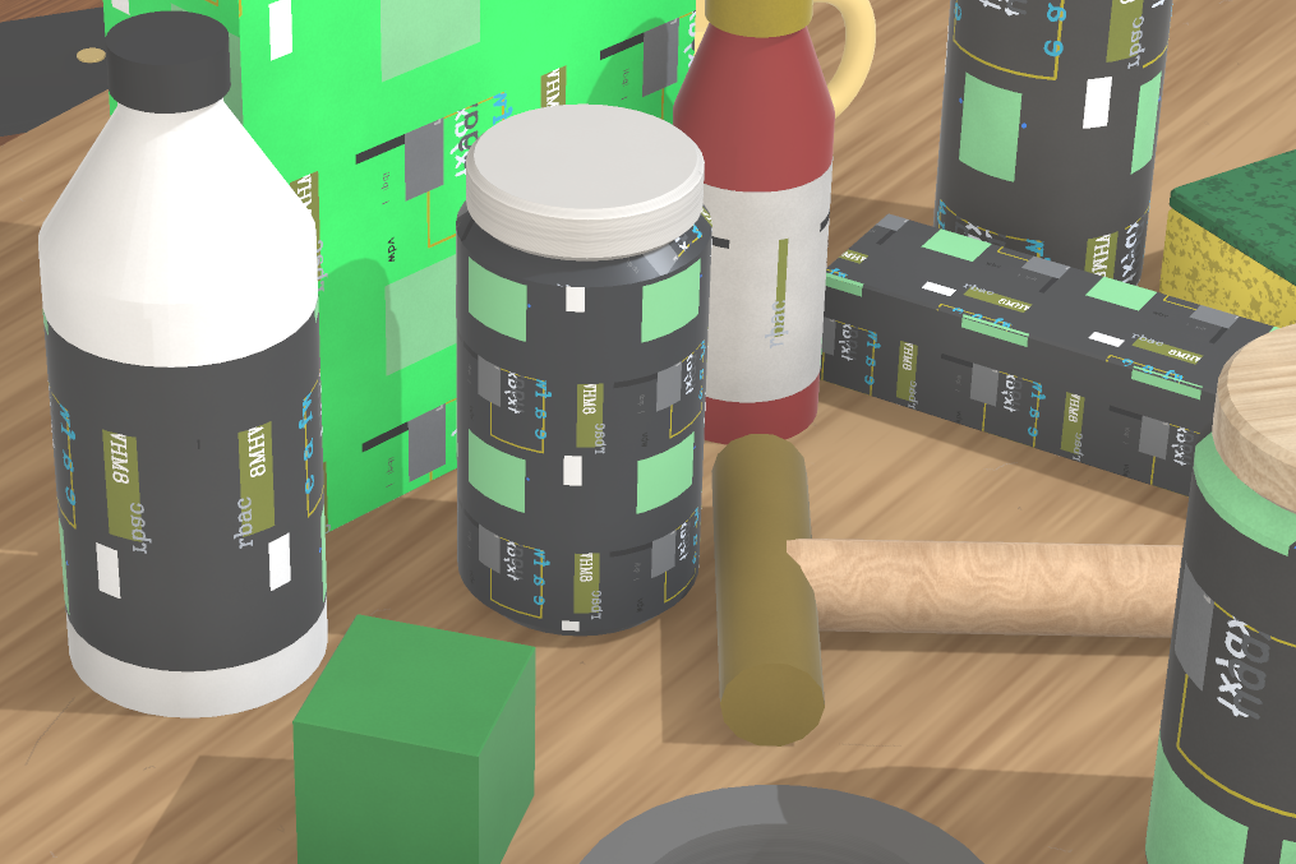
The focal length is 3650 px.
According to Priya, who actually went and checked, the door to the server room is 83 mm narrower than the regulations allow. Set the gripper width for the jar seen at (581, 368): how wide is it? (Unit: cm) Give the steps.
Depth ≈ 95.7 cm
Opposite edges: (456, 370), (706, 370)
Apparent size = 706 - 456 = 250 px
Real size = depth * apparent size / focal length = 95.7 * 250 / 3650 = 6.6 cm
